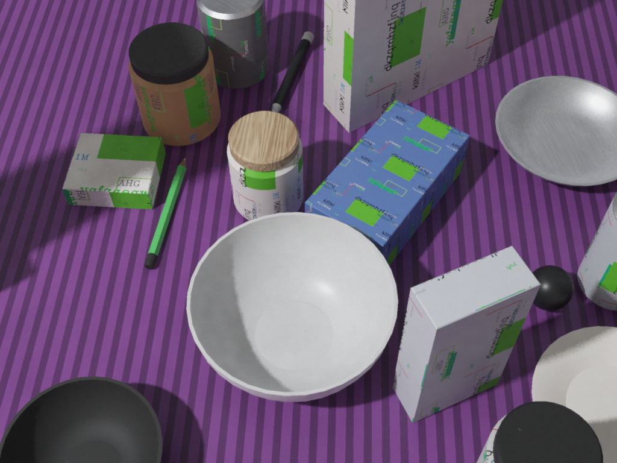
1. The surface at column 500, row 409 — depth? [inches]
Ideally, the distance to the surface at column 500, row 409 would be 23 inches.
27.8 inches
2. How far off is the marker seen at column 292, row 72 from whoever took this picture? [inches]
36.7 inches
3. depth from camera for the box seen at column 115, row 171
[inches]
32.6 inches
